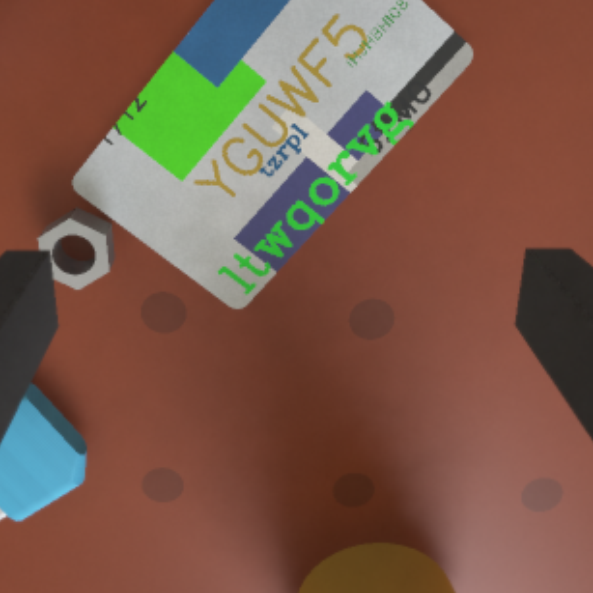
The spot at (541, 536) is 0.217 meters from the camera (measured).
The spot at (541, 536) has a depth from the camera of 0.217 meters.
